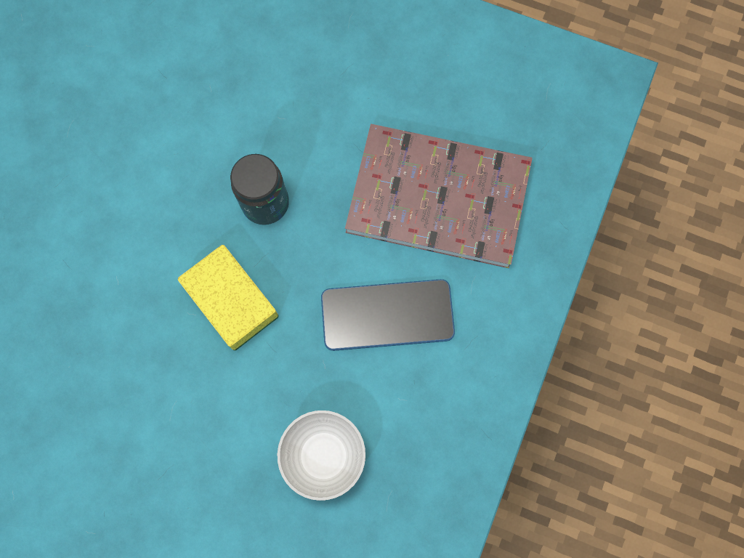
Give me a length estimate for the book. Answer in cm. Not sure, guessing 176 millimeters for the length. 20.9 cm
